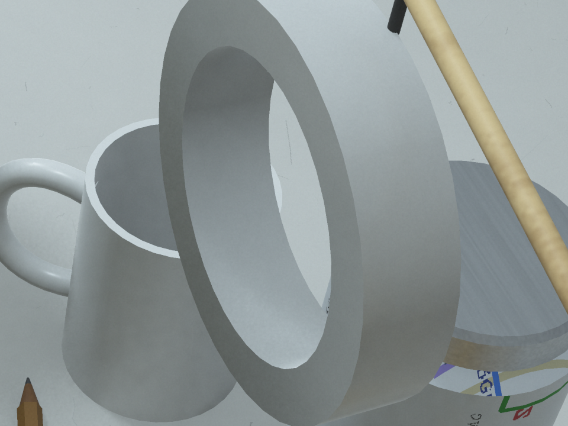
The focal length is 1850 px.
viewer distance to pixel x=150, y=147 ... 63.5 centimetres
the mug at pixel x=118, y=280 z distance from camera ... 60.2 centimetres
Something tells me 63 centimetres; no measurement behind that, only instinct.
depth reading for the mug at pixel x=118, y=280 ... 60.2 centimetres
